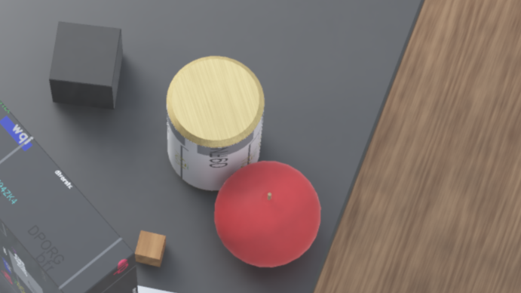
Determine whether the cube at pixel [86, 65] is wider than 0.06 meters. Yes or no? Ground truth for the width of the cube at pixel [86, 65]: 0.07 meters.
Yes

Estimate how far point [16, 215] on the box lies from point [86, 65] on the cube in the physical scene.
Approximately 0.39 meters

